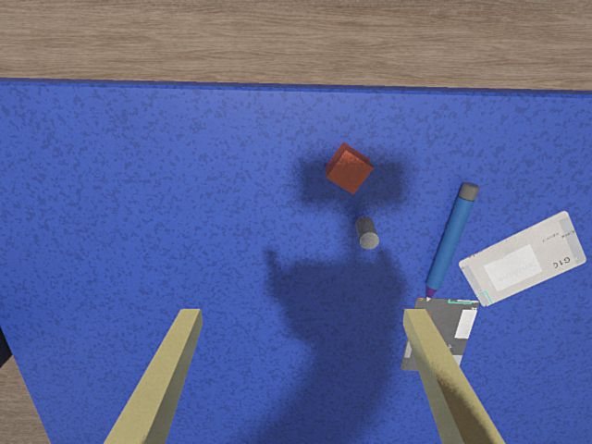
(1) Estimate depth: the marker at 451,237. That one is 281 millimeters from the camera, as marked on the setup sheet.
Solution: 281 millimeters
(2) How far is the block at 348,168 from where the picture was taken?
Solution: About 249 millimeters
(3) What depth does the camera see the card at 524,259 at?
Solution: About 300 millimeters
